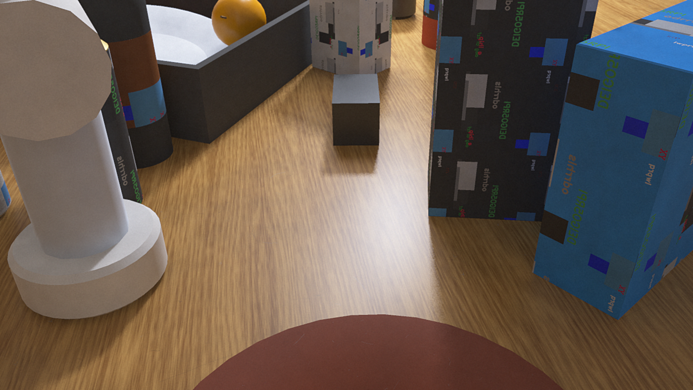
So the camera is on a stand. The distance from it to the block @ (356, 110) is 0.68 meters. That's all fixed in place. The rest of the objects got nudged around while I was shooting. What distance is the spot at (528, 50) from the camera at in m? 0.48 meters
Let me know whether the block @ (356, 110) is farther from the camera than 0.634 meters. yes
